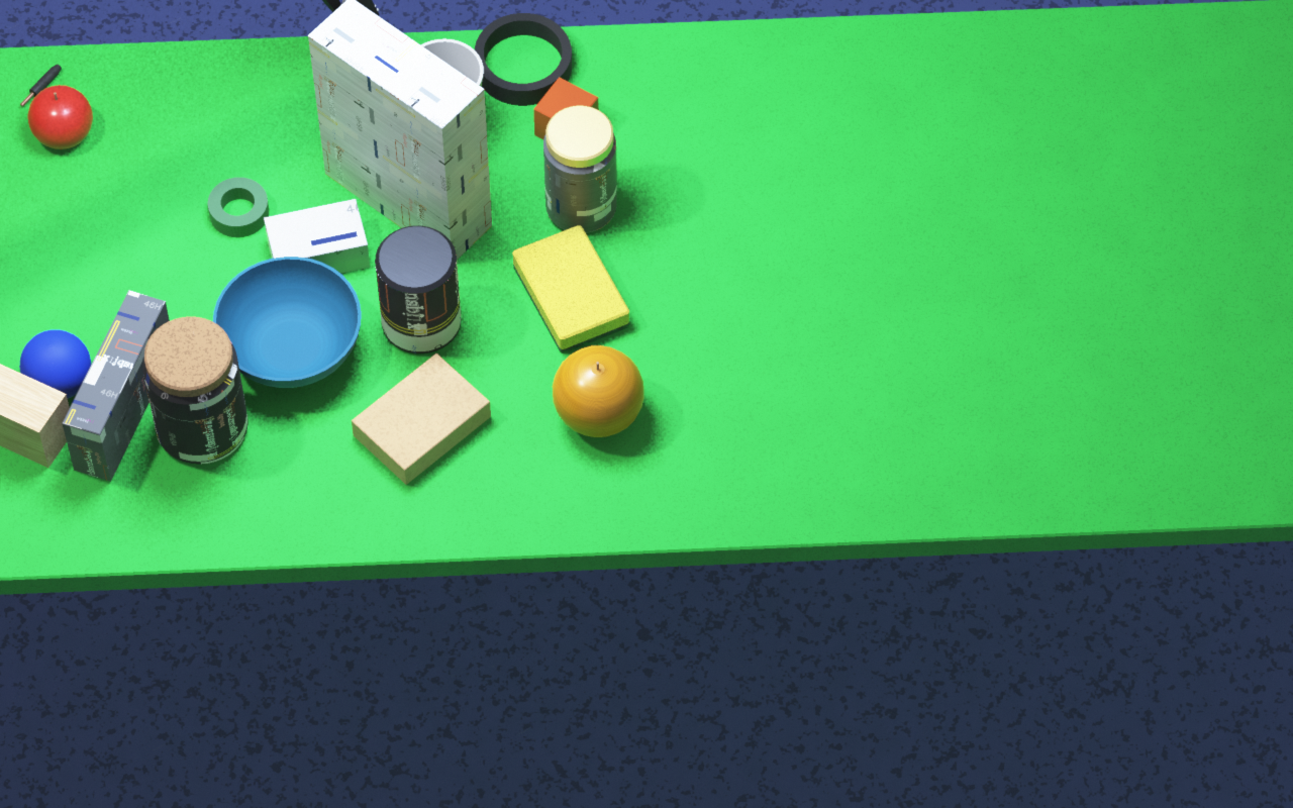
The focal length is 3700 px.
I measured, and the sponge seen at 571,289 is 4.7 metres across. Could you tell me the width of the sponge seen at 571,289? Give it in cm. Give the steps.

4.7 metres can't be right, so I'll go by the picture.
Depth ≈ 343.3 cm
Endpoints: (535, 308), (605, 270)
Apparent size = √((605 − 535)² + (308 − 270)²) = 80 px
Physical size = depth × apparent size ÷ focal length = 343.3 × 80 ÷ 3700 = 7.4 cm
